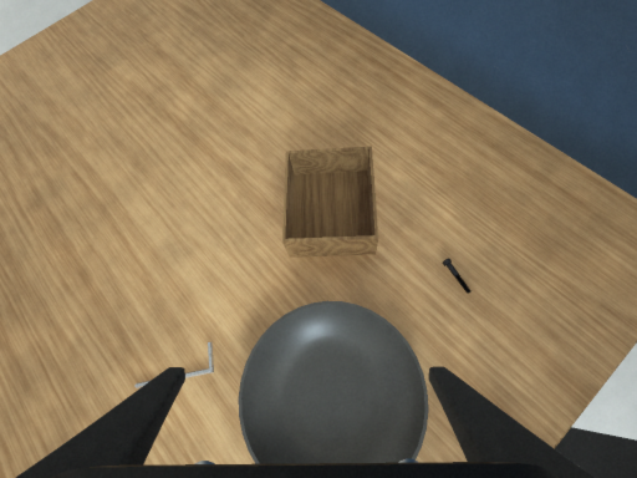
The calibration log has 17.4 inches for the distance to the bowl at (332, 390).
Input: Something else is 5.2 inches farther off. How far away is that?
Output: Going by the figure you gave, it's 22.6 inches.
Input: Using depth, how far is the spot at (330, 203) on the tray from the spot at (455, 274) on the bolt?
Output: 8.3 inches
